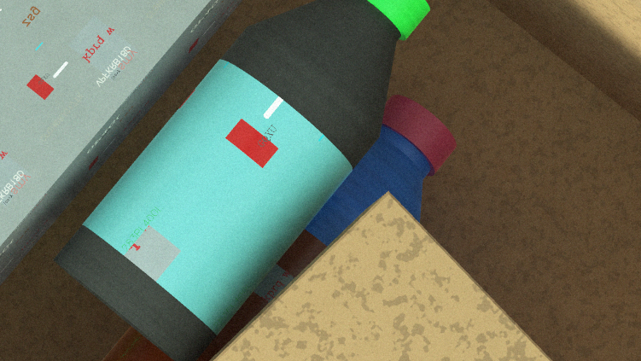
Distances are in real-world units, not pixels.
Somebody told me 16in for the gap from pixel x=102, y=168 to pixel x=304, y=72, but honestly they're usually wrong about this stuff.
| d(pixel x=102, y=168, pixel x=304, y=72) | 7in |
